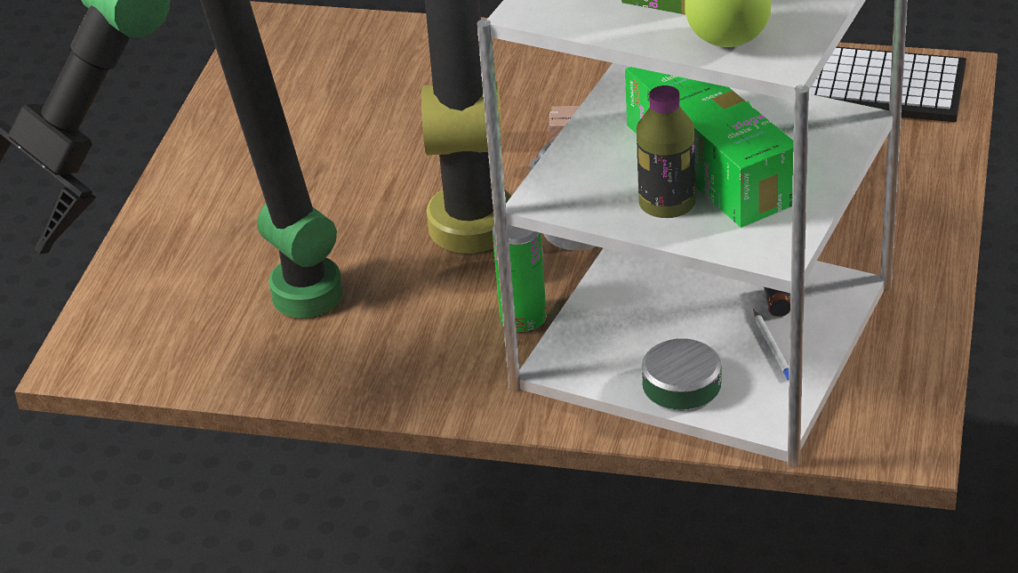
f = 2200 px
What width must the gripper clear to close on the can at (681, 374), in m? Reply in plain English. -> Looks like 0.08 metres.
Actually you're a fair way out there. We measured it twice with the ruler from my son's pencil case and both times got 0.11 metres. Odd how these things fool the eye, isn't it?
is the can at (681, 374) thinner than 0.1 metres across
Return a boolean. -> false
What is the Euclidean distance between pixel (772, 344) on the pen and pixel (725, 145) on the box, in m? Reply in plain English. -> 0.4 metres
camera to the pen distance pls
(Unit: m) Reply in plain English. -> The camera is 3.2 metres from the pen.
